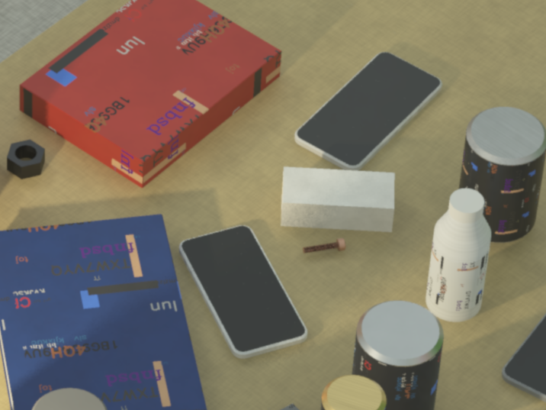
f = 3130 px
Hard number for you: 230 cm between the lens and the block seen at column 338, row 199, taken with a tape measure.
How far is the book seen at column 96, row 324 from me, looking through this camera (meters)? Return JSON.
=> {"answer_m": 2.21}
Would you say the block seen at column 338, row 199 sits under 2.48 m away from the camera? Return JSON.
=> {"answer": true}
